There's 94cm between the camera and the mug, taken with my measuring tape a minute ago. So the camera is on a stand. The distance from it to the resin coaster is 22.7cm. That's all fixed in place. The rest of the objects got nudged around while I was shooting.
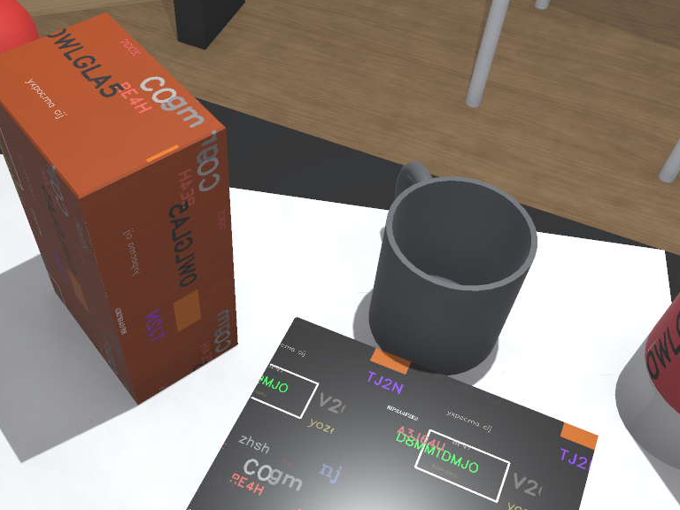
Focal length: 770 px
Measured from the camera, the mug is 94cm away.
